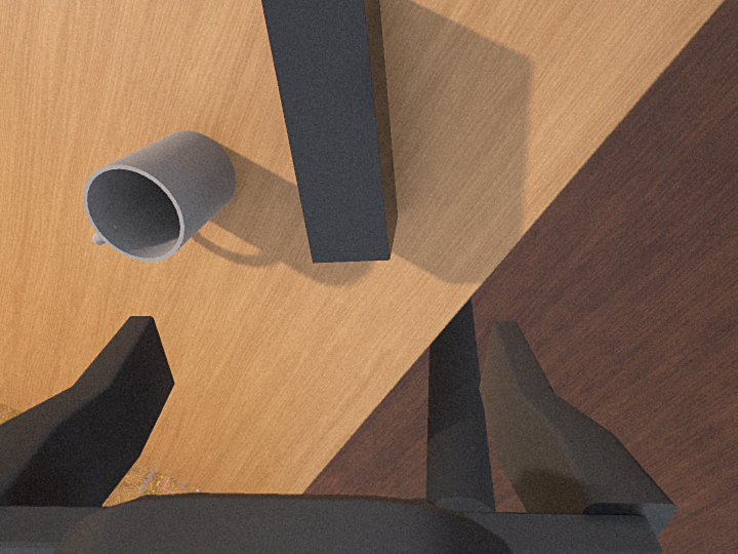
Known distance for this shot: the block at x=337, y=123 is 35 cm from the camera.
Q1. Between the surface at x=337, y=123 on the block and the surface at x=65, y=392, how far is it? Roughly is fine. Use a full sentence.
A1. Going straight from the surface at x=337, y=123 on the block to the surface at x=65, y=392 covers 29 cm.

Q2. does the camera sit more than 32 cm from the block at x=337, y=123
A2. Yes.

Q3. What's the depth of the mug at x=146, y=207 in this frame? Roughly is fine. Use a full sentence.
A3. Seen from the camera, the mug at x=146, y=207 lies at a depth of 47 cm.

